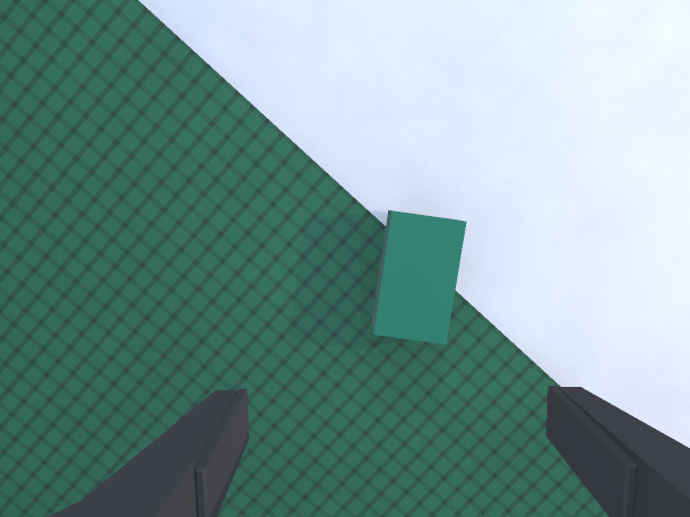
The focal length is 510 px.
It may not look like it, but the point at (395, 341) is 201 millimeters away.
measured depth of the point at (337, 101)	192 millimeters
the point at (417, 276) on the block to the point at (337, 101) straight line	73 millimeters
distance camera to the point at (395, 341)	201 millimeters
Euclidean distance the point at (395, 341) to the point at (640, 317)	99 millimeters
